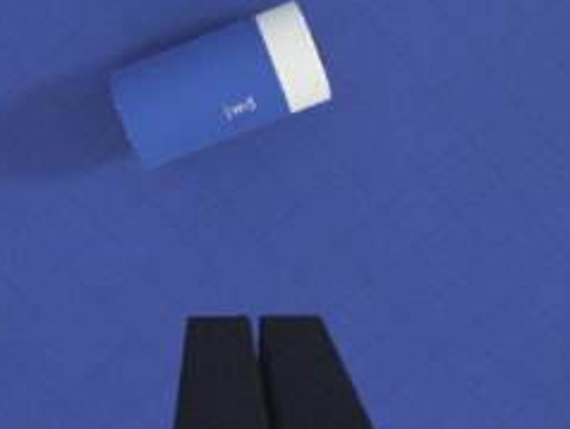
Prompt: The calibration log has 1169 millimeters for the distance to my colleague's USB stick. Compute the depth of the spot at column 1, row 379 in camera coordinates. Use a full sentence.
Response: The spot at column 1, row 379 is at a depth of 314 millimeters.

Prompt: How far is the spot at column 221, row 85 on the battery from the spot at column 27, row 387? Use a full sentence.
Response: A straight line from the spot at column 221, row 85 on the battery to the spot at column 27, row 387 would be 112 millimeters long.

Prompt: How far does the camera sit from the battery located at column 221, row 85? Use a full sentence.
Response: The distance from the camera to the battery located at column 221, row 85 is 265 millimeters.

